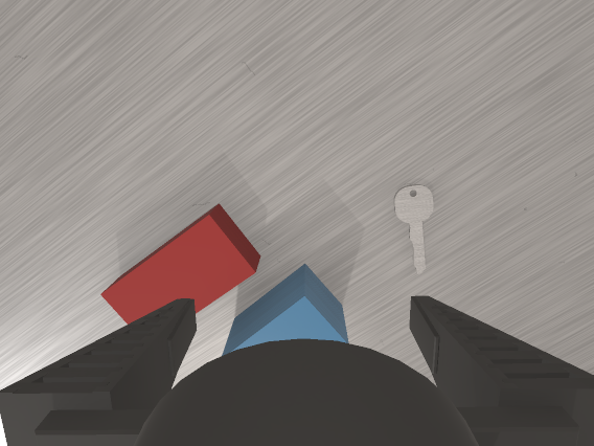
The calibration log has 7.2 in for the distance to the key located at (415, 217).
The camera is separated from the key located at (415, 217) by 7.2 in.
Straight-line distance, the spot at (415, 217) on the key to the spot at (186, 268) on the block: 4 in.
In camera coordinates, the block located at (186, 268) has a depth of 6.8 in.
